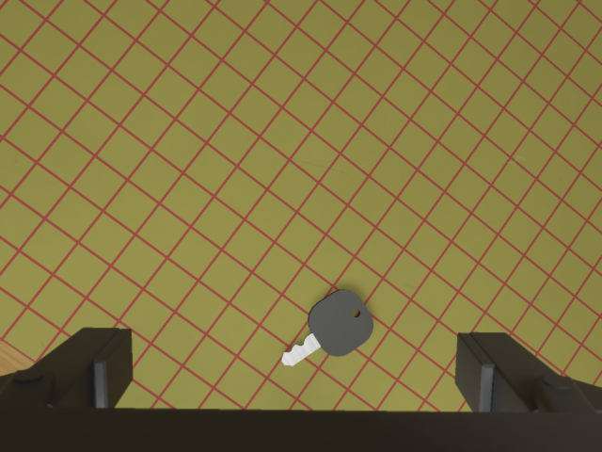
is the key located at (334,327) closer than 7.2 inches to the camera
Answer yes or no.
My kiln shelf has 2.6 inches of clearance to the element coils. no
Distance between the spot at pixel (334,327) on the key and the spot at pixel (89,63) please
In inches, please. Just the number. 6.3
